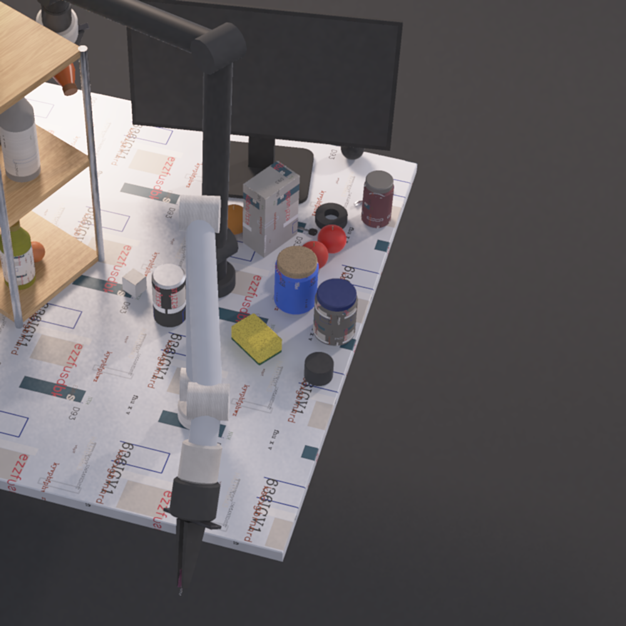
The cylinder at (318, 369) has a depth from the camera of 3.1 m.
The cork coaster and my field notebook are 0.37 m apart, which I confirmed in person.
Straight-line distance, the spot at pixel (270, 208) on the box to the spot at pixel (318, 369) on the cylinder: 0.36 m.
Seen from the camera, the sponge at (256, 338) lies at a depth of 3.14 m.
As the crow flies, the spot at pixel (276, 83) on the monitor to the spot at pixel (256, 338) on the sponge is 0.54 m.
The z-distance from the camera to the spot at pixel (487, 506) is 3.71 m.
